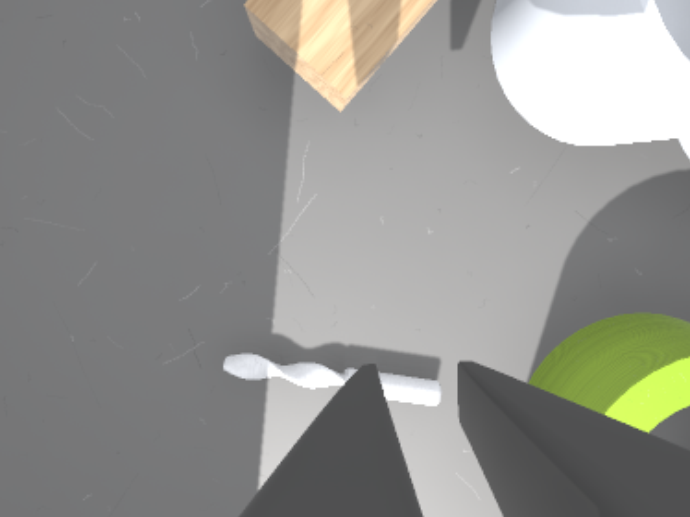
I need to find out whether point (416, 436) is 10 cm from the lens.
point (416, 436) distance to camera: 22.9 cm
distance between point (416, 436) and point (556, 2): 18 cm
